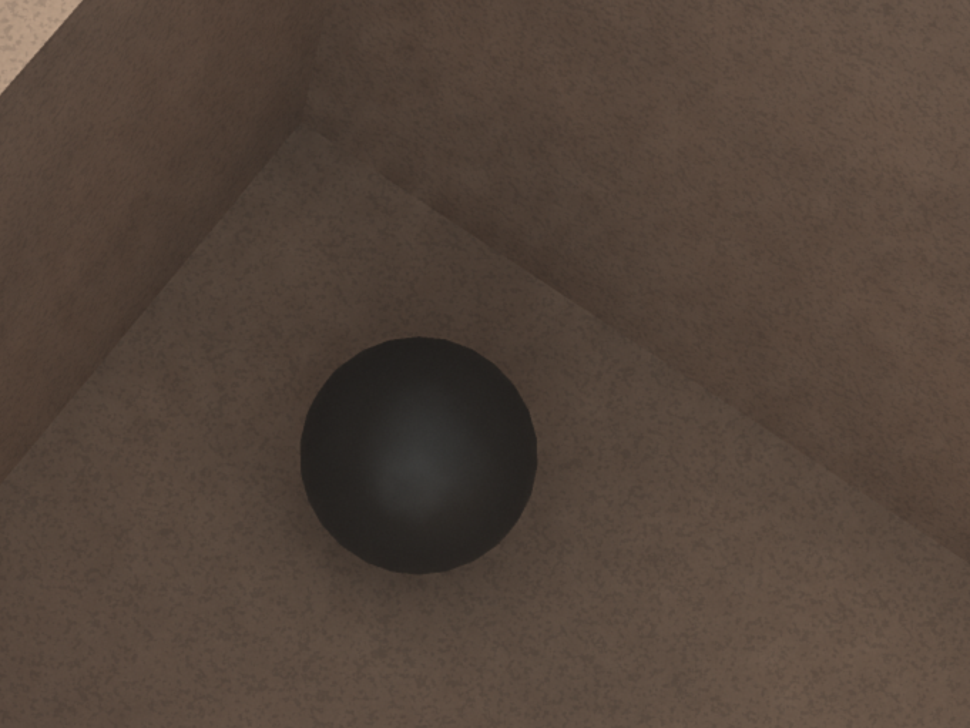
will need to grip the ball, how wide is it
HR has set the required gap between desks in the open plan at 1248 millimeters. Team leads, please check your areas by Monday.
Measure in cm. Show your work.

Distance from the camera ~ 97.9 cm
Edges: (301, 455), (536, 455)
Apparent size = 536 - 301 = 235 px
Focal length ~ 5490 px
True size = distance from the camera * apparent size / focal length = 97.9 * 235 / 5490 = 4.2 cm
